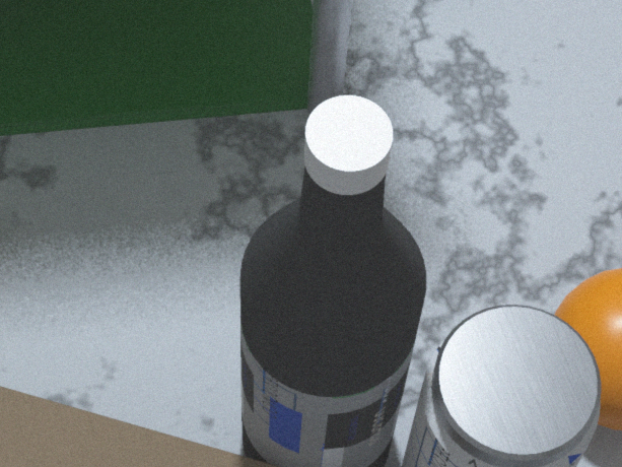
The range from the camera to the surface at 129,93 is 90 cm.
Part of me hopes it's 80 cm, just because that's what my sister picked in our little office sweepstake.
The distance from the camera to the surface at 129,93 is 90 cm.
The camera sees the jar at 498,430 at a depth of 67.3 cm.
